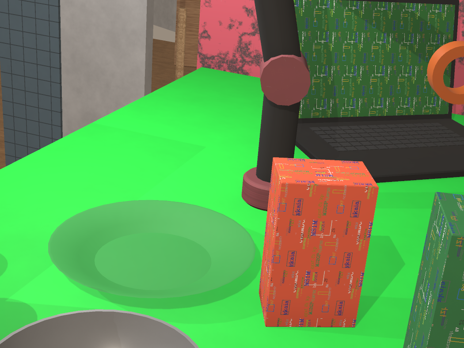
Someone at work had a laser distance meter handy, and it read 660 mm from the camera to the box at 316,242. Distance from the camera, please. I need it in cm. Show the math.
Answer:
Depth = 66.0 cm (given)
So the depth is 66.0 cm.
